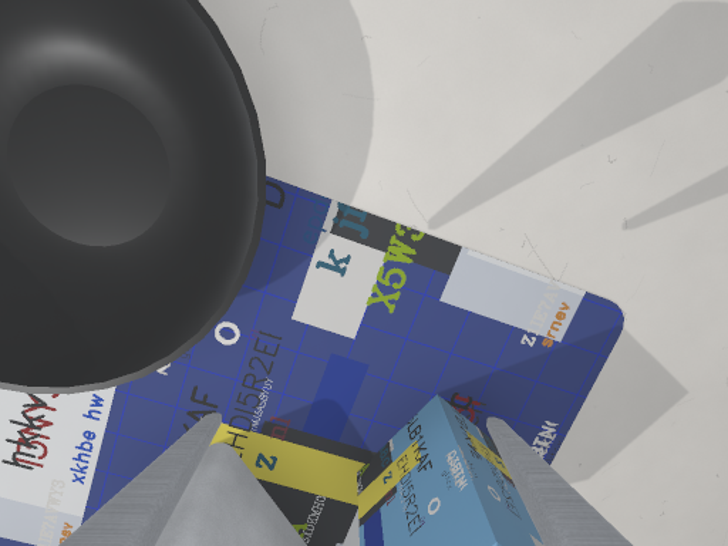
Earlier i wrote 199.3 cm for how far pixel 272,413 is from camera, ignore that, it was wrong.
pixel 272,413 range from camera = 22.8 cm.
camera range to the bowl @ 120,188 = 19.3 cm.
